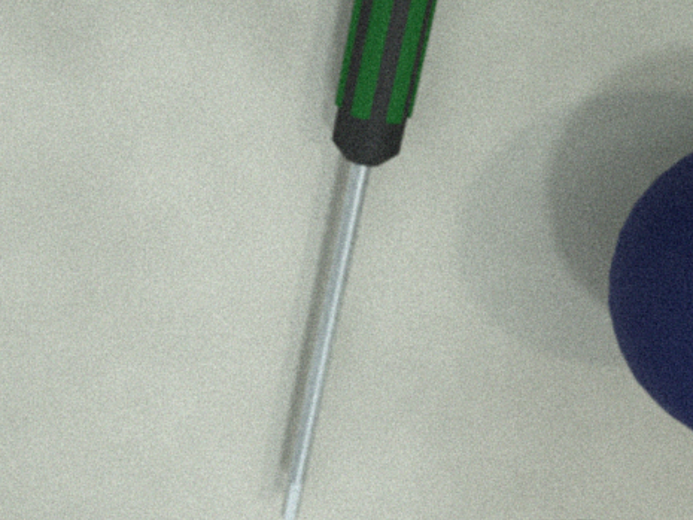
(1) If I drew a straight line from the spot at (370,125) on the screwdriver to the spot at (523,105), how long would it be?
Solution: 3.3 cm
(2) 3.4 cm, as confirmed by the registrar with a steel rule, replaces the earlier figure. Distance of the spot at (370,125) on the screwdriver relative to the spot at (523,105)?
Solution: 3.4 cm
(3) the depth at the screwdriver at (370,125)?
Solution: 23.1 cm
